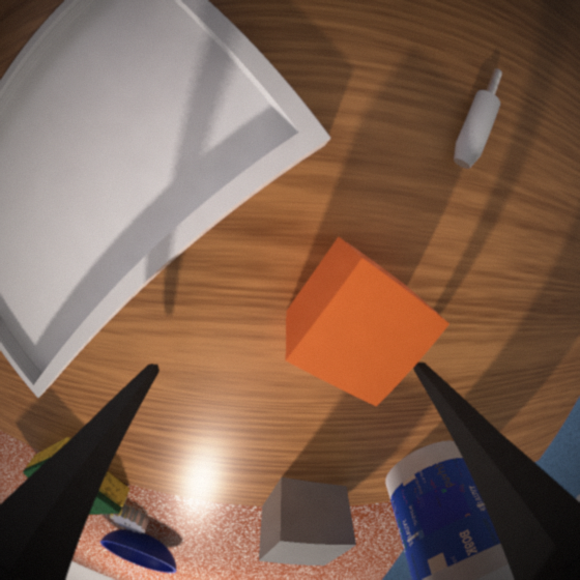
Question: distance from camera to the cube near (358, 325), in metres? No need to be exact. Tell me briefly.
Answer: Depth: 0.08 m.

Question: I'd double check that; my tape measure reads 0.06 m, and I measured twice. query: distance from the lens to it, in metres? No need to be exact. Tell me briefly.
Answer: The depth is 0.06 m.

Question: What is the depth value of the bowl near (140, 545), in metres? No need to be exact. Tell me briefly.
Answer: The camera is 0.14 m from the bowl near (140, 545).

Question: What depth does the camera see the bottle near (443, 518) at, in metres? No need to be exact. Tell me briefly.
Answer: That's 0.08 m.

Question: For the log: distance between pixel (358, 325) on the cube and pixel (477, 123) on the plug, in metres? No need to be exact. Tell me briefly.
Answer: Straight line: 0.07 m.

